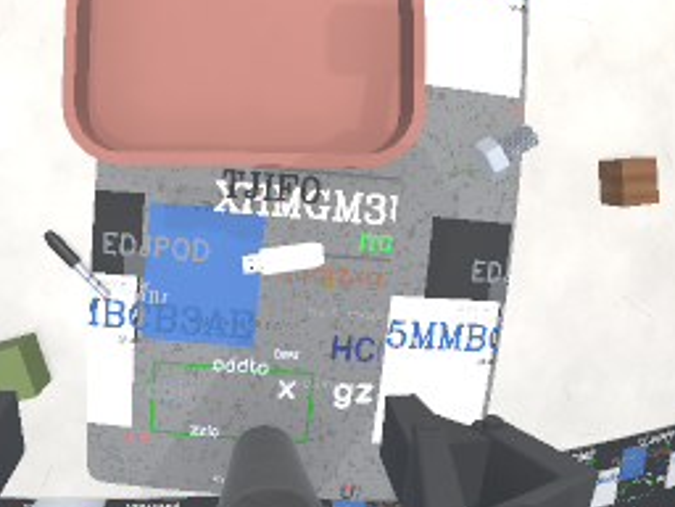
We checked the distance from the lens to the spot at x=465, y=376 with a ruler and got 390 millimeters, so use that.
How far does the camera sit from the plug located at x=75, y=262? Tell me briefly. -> Depth: 337 millimeters.
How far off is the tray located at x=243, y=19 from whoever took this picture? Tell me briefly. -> That's 338 millimeters.
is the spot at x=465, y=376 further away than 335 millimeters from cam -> Yep.
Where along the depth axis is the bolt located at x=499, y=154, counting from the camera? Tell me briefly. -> The depth is 351 millimeters.
